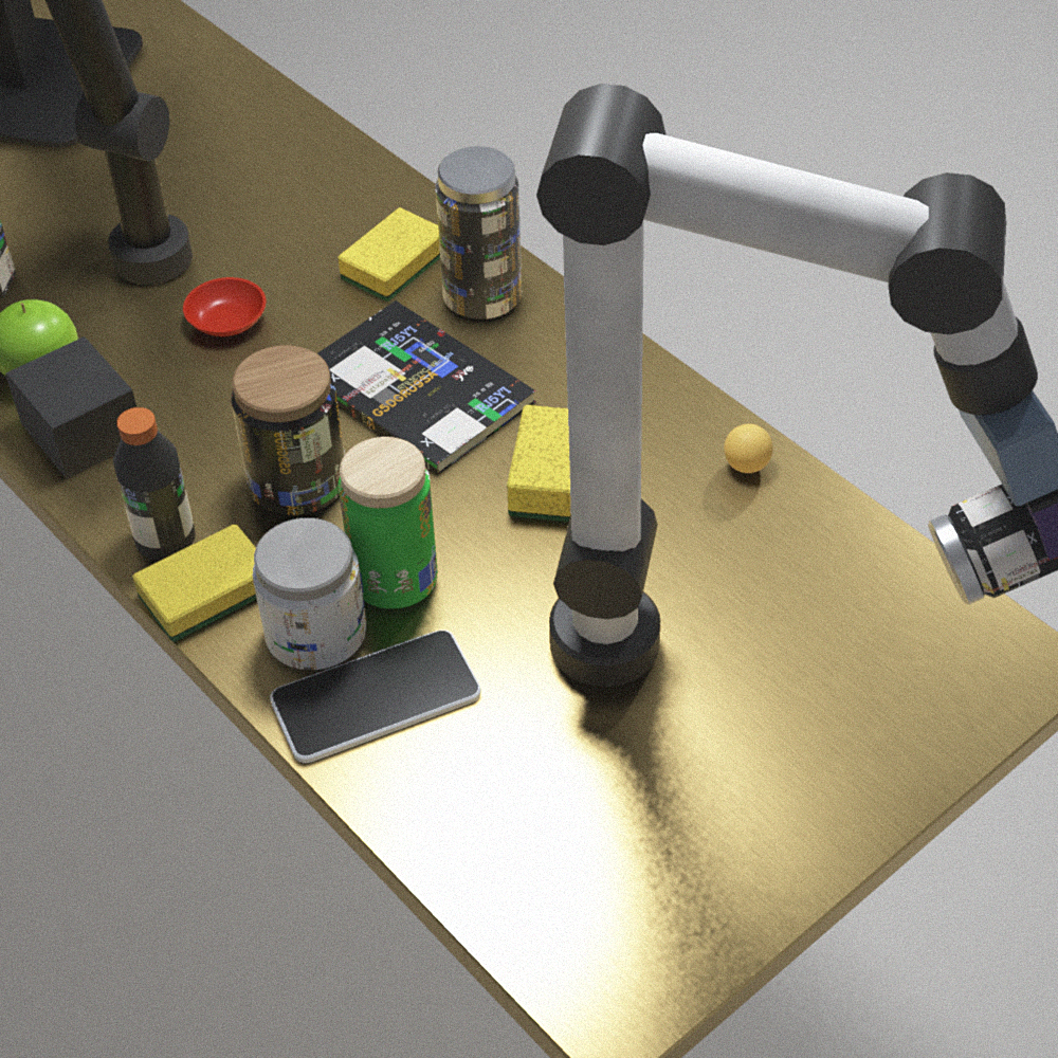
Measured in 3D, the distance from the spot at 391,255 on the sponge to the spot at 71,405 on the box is 1.2 feet.
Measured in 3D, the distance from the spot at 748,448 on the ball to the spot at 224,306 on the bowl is 1.8 feet.
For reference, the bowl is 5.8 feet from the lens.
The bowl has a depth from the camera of 5.8 feet.
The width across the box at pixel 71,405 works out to 0.3 feet.
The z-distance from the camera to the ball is 5.2 feet.
